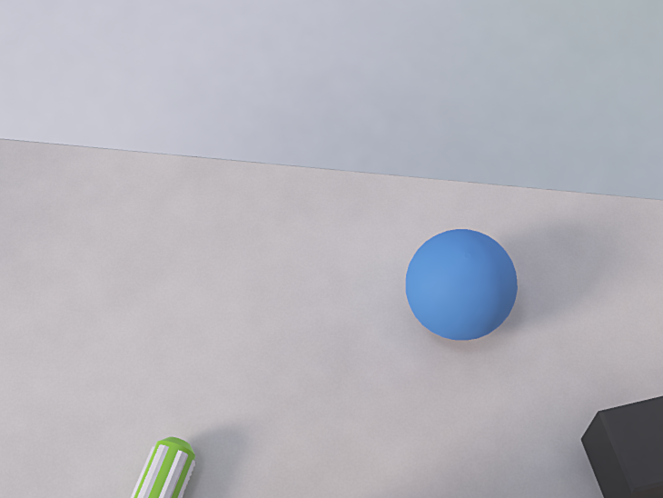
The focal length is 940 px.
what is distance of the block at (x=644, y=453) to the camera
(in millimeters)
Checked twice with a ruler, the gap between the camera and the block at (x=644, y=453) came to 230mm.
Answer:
230mm
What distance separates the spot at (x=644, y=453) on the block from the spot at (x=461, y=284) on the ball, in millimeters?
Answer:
61mm
